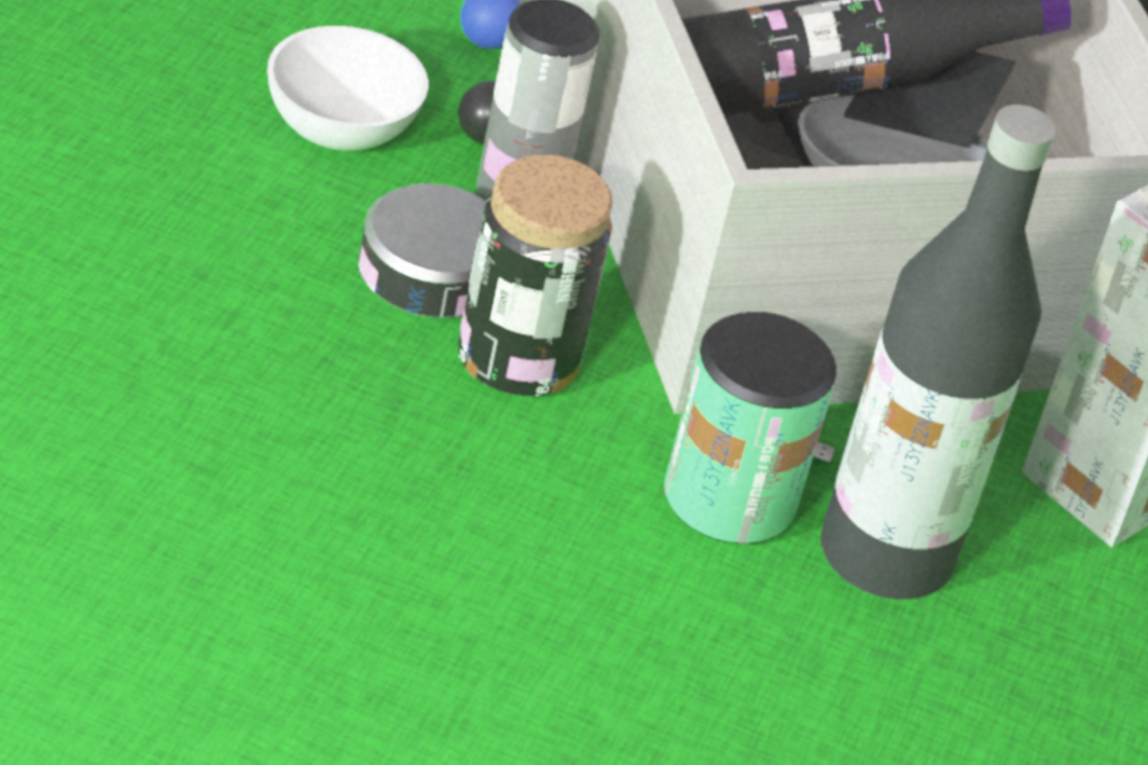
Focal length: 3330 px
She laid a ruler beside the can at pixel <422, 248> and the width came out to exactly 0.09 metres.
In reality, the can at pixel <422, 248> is 0.09 metres wide.
